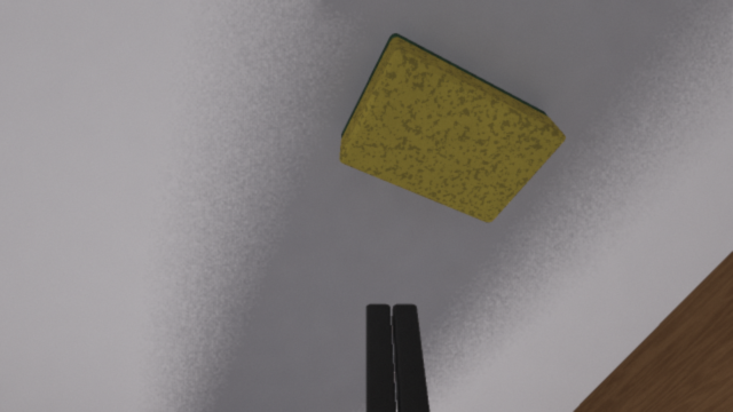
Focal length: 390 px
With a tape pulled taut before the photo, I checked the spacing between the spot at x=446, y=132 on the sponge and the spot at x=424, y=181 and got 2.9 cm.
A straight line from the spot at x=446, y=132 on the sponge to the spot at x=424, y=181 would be 2.9 cm long.
